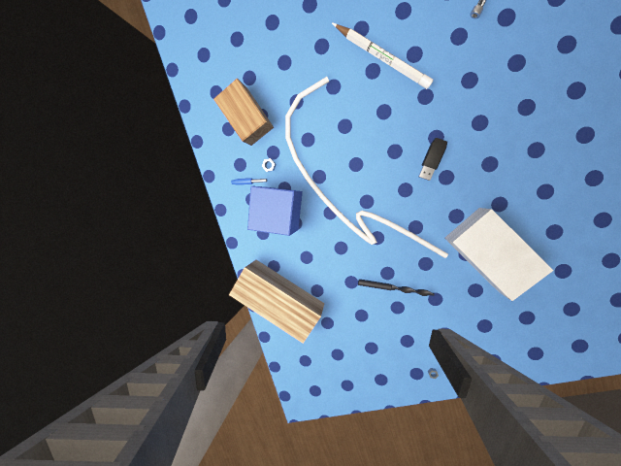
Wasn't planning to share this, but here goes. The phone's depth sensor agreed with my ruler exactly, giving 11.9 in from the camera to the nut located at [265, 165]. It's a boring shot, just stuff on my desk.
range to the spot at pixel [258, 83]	11.6 in
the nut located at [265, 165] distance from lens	11.9 in
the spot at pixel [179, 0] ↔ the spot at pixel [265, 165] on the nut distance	8.1 in
